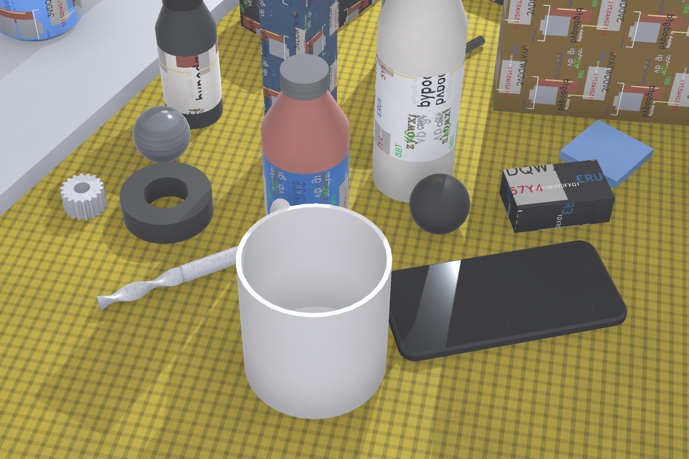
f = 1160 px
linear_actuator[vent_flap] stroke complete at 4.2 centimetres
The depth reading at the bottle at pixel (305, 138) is 71 centimetres.
